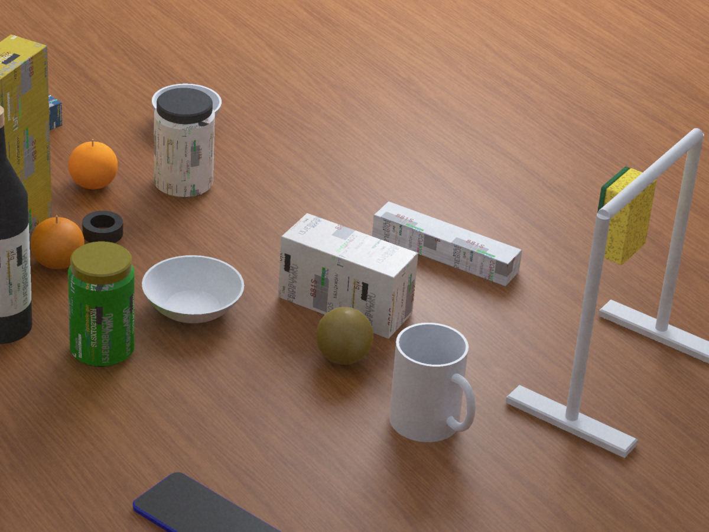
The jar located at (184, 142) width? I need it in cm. 8
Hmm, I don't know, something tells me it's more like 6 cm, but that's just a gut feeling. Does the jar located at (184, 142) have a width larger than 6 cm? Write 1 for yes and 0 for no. 1
